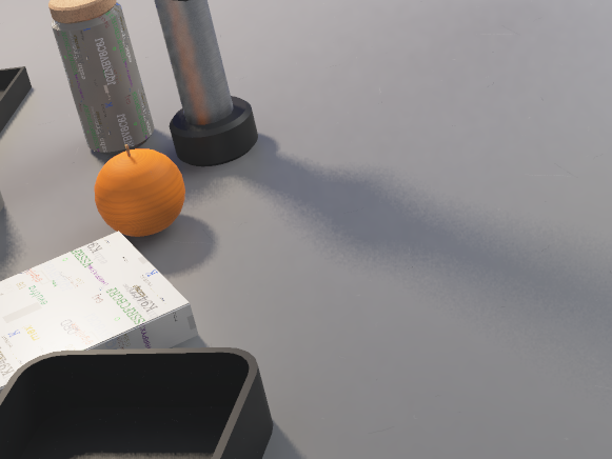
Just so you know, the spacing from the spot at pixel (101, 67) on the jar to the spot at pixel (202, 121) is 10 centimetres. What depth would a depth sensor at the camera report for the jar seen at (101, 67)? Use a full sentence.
The jar seen at (101, 67) has a depth from the camera of 129.1 centimetres.
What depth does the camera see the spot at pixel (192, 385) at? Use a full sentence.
The spot at pixel (192, 385) is at a depth of 97.7 centimetres.
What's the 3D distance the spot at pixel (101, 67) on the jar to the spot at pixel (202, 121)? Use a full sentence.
A string stretched from the spot at pixel (101, 67) on the jar to the spot at pixel (202, 121) would measure 10 centimetres.
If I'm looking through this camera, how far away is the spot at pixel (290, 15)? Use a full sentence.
The spot at pixel (290, 15) is at a depth of 153.3 centimetres.
